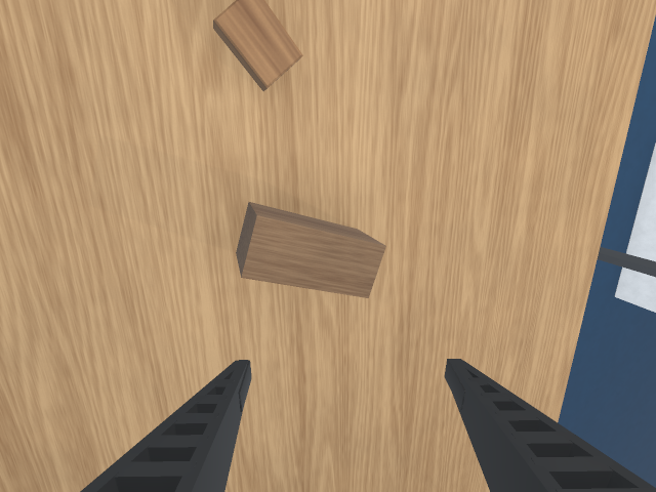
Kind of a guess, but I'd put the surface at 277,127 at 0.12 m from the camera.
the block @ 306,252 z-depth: 0.179 m
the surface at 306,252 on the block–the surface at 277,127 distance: 0.078 m
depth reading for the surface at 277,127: 0.197 m
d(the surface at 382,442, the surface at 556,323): 0.206 m
